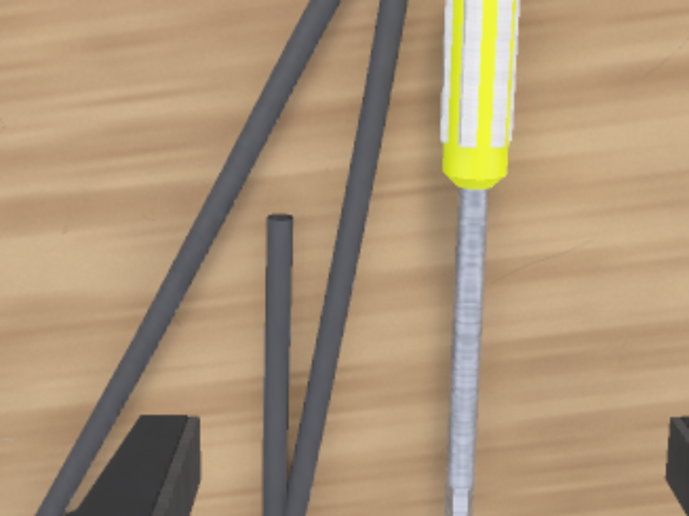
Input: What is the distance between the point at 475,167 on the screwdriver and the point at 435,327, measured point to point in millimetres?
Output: 45 mm
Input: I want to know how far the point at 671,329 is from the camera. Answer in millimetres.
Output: 230 mm
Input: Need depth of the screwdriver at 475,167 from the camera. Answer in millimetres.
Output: 203 mm
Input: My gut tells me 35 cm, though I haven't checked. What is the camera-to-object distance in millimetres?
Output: 203 mm
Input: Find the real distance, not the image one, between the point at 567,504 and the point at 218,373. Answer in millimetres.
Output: 92 mm
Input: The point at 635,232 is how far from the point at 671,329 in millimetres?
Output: 26 mm
